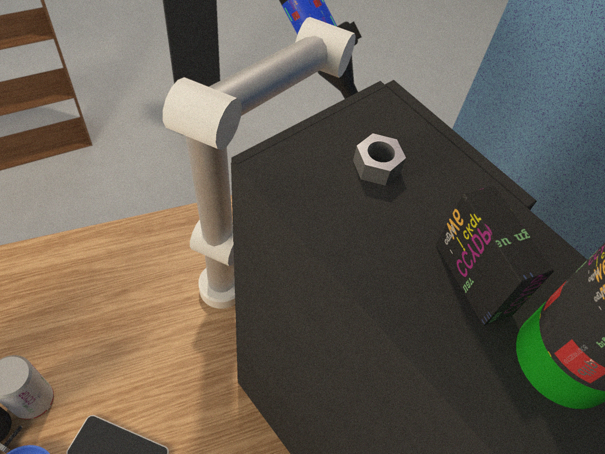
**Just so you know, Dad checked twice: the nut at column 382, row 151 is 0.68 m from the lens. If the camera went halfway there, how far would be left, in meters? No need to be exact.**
0.34 m

